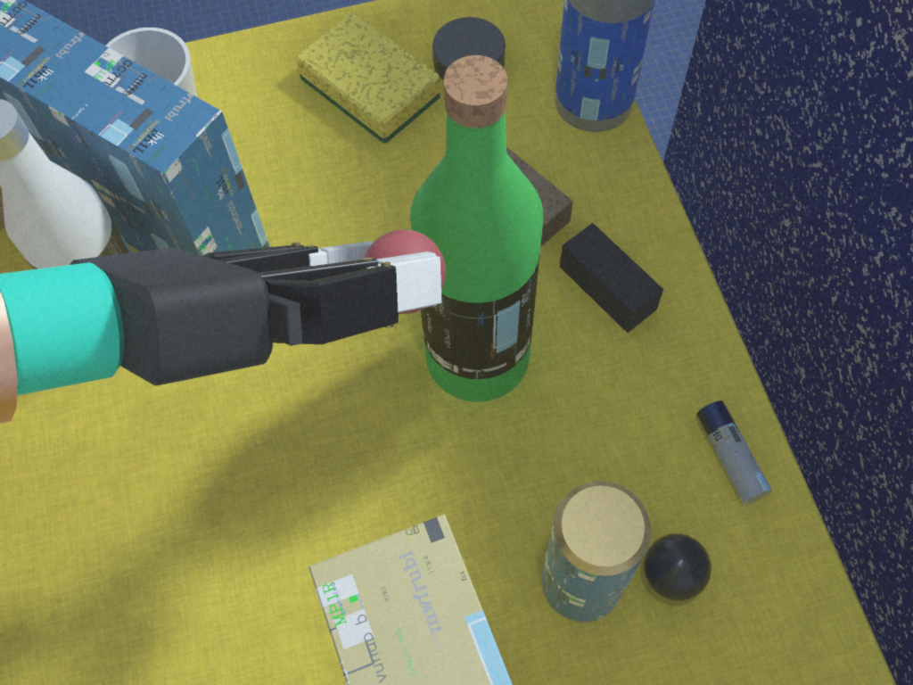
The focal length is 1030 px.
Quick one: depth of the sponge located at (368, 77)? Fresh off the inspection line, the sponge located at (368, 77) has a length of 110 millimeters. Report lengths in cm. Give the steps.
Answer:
Real size = 11.0 cm (from the question)
Endpoints: (319, 37), (418, 114)
Apparent size = sqrt((418 - 319)**2 + (114 - 37)**2) = 125 px
Depth = focal length * real size / apparent size = 1030 * 11.0 / 125 = 90.6 cm
